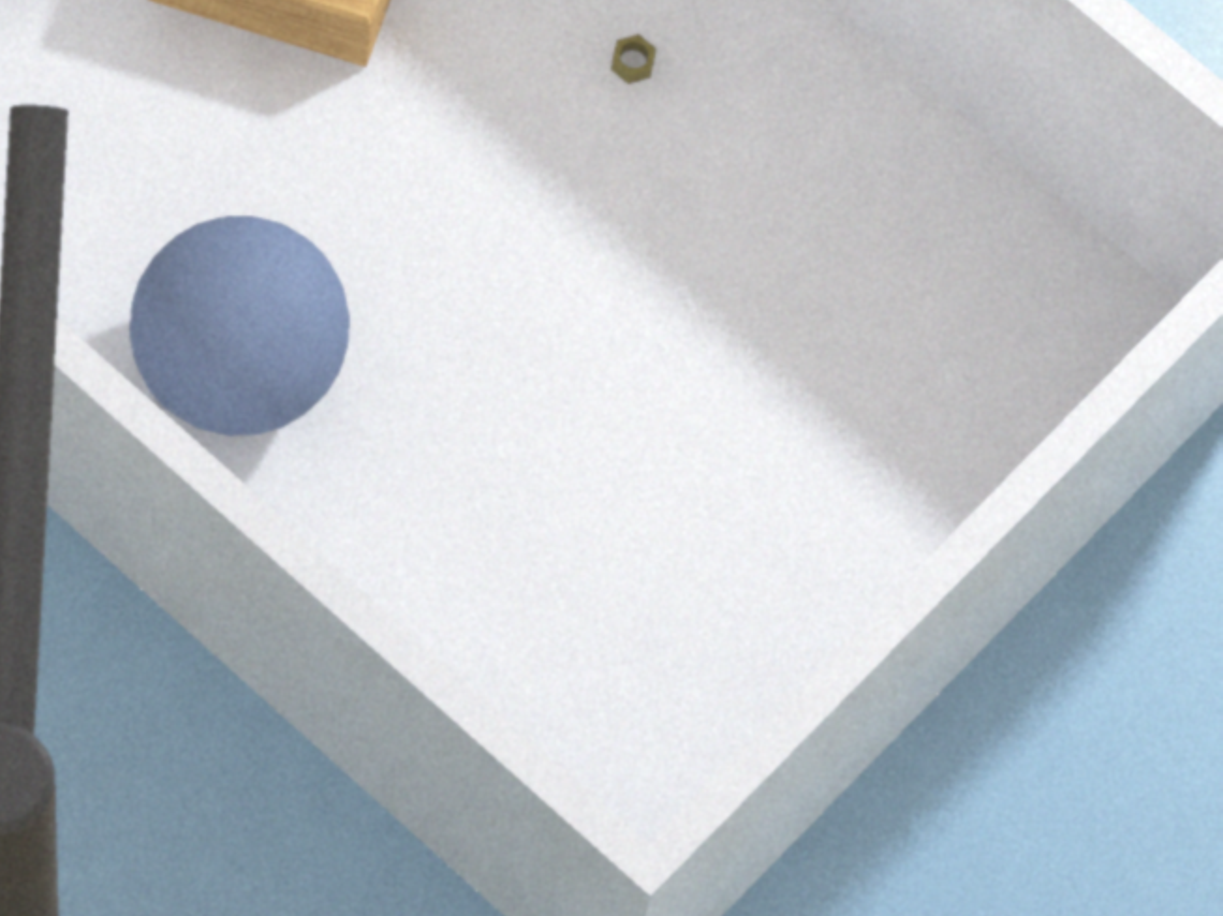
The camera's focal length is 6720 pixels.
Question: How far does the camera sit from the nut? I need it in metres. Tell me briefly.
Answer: The camera is separated from the nut by 2.09 m.

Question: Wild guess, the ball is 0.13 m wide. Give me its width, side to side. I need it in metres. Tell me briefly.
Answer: The ball measures 0.07 m across.

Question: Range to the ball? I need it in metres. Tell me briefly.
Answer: The distance from the camera to the ball is 2 m.

